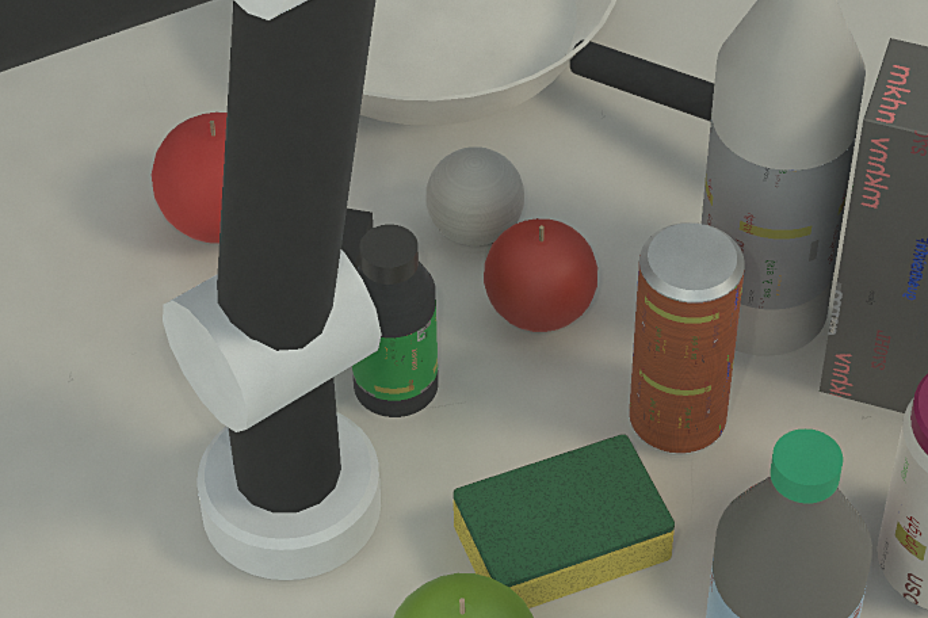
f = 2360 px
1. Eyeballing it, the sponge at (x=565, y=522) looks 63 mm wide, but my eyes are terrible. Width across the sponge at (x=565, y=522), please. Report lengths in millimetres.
~71 mm
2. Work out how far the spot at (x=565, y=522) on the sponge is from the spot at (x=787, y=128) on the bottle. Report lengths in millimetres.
~229 mm
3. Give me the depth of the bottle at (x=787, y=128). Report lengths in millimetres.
~1181 mm
